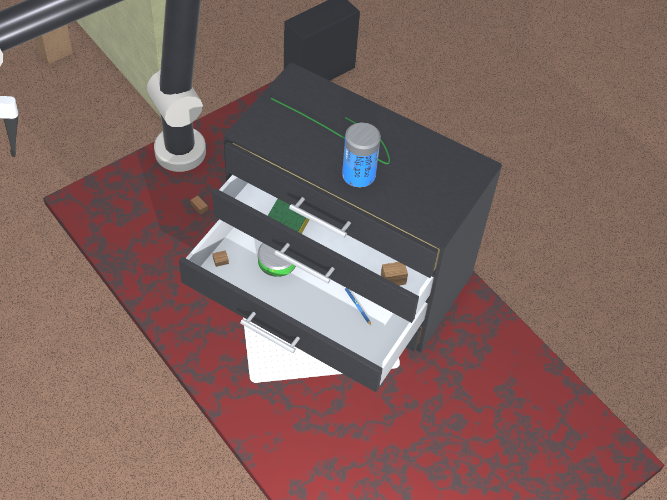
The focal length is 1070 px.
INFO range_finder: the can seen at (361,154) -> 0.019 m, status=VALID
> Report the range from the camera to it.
It looks closer to 2 m, so I'd double-check that 0.019 m.
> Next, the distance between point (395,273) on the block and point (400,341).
My estimate is 0.14 m.
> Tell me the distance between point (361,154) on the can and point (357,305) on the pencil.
Close to 0.39 m.
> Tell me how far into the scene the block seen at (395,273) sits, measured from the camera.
It's about 2.15 m away.
